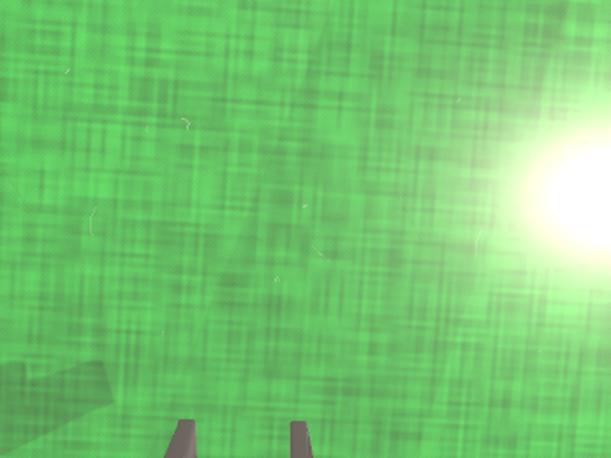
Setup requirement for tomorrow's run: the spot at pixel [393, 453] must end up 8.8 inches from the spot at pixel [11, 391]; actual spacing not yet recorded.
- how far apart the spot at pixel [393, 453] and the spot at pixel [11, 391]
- Estimated: 6.5 inches.
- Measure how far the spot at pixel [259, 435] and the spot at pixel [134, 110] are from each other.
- Roughly 5.8 inches in a straight line.
